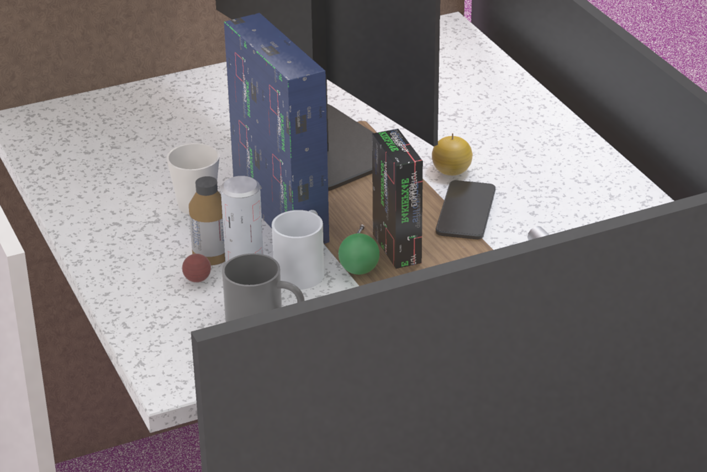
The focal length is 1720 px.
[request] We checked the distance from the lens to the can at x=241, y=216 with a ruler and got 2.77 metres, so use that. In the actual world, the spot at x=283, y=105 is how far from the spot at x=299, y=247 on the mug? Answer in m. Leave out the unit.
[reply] 0.23
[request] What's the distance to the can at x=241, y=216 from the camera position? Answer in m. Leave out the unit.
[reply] 2.77
